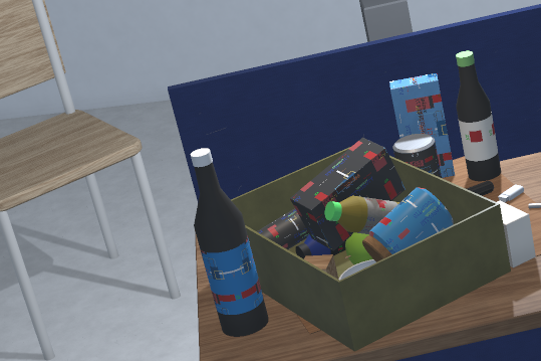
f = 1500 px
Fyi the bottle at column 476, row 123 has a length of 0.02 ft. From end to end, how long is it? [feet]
It looks closer to 0.8 ft, so I'd double-check that 0.02 ft.

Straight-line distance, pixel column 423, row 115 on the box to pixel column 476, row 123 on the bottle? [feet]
0.3 ft

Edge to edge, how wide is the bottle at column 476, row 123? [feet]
0.2 ft

